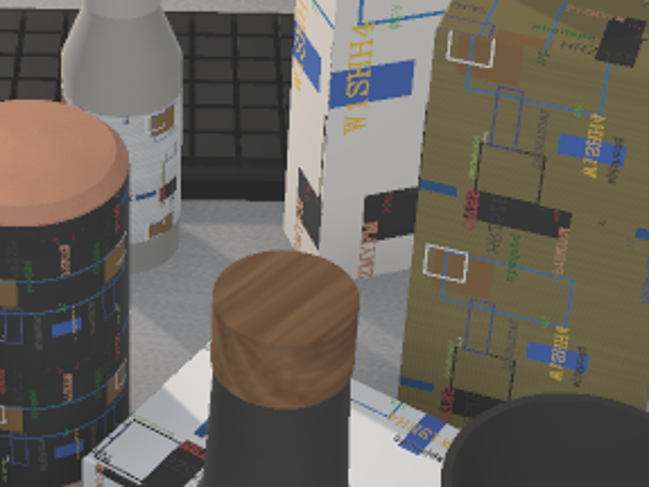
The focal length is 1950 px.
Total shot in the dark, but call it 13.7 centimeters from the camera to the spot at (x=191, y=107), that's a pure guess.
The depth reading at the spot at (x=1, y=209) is 59.4 centimeters.
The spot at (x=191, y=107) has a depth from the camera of 83.2 centimeters.
